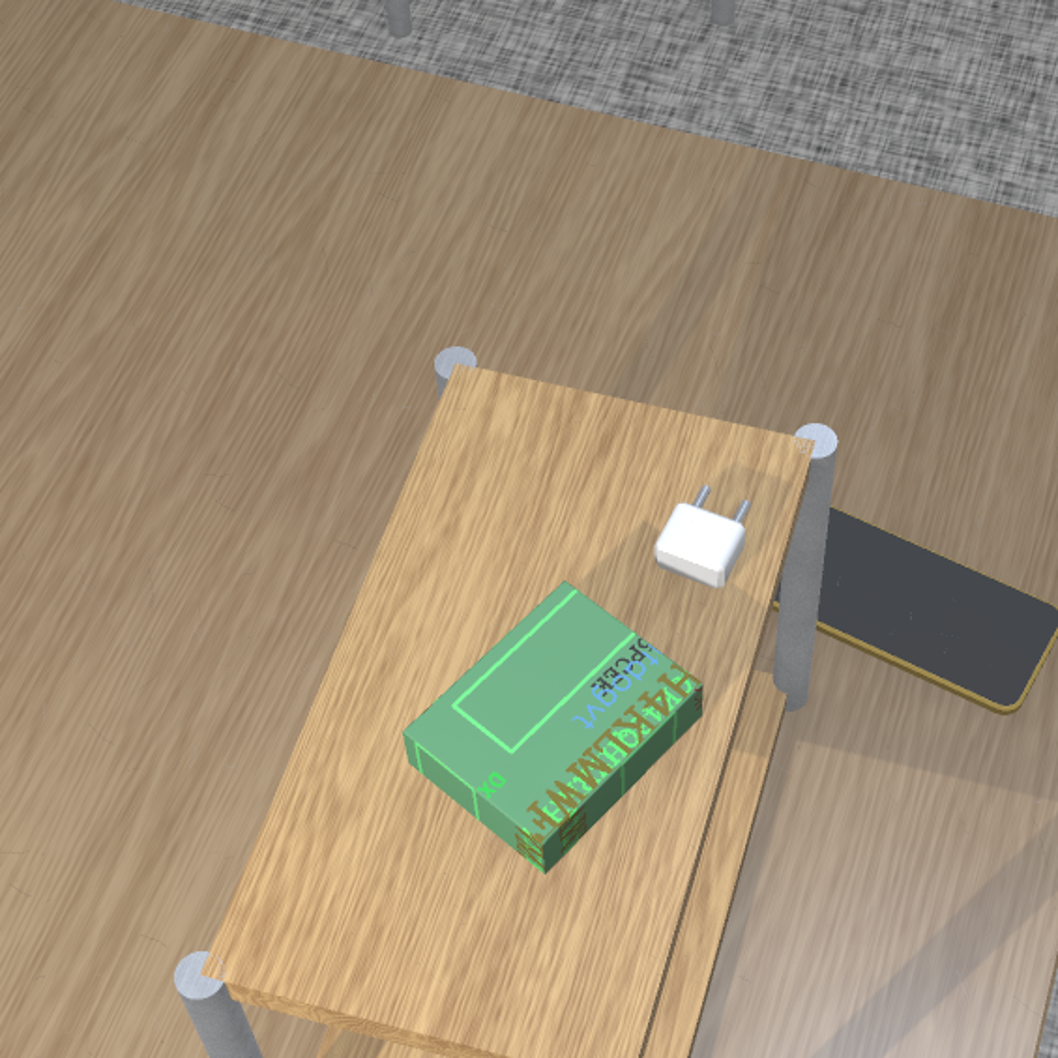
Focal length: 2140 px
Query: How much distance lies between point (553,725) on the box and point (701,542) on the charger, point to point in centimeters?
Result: 11.2 centimeters
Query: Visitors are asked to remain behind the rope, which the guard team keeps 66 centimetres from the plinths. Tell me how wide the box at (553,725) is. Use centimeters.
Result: 9.9 centimeters
